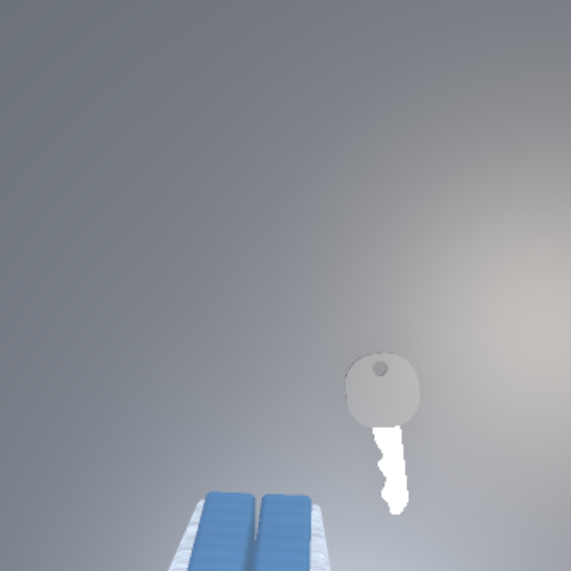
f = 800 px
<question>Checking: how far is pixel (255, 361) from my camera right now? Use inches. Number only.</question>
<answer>8.8</answer>
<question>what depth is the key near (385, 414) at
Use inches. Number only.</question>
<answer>8.7</answer>
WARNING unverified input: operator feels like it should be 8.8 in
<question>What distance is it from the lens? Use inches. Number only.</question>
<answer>8.7</answer>
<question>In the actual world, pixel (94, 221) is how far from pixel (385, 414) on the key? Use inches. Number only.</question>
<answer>3.8</answer>
